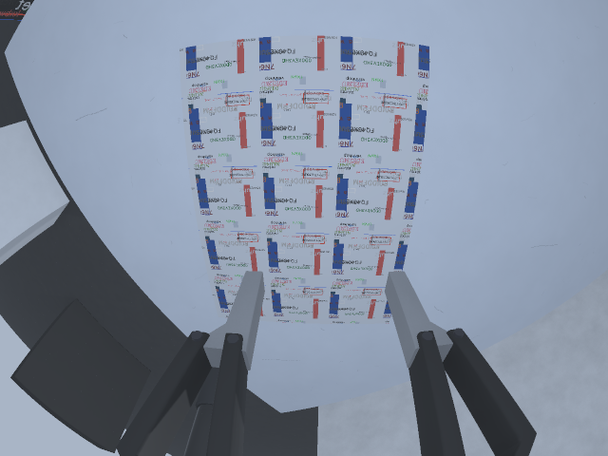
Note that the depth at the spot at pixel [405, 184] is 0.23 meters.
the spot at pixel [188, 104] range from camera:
0.206 meters
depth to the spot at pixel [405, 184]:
0.23 meters
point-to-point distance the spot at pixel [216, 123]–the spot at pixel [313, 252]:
0.148 meters
